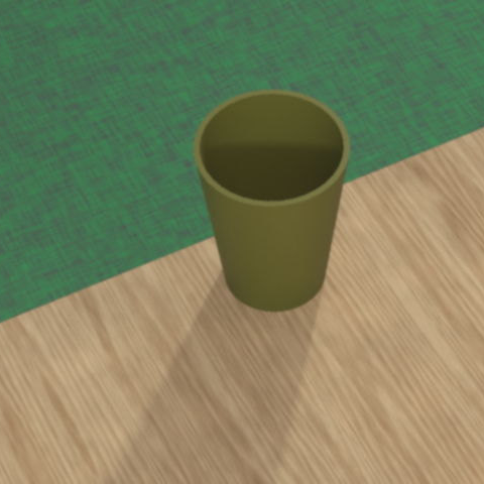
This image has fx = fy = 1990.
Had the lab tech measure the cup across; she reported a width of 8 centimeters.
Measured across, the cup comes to 8 centimeters.
